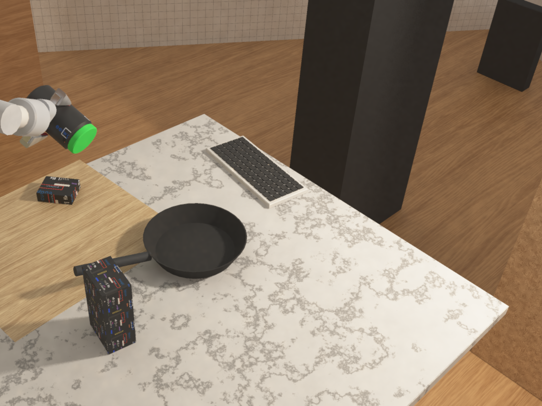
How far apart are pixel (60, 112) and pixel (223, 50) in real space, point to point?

About 9.6 feet.

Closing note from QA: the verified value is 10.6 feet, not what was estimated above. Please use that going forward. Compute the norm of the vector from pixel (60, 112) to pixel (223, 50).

I'll go with the given 10.6 feet.

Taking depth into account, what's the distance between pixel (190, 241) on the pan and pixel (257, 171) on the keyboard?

Straight line: 1.2 feet.

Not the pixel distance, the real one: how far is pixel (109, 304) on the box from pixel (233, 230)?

It comes to 1.6 feet.

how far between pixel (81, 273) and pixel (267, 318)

It comes to 1.5 feet.

